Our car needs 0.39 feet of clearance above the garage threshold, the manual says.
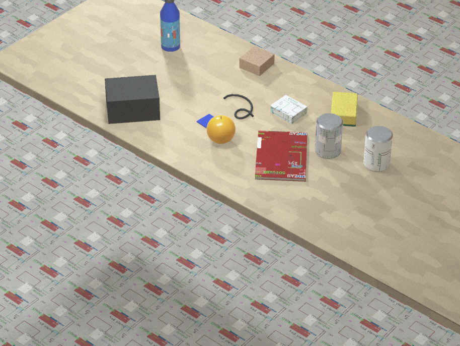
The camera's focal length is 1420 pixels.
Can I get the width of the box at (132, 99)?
Approx. 0.5 feet.
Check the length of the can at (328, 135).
Approx. 0.4 feet.
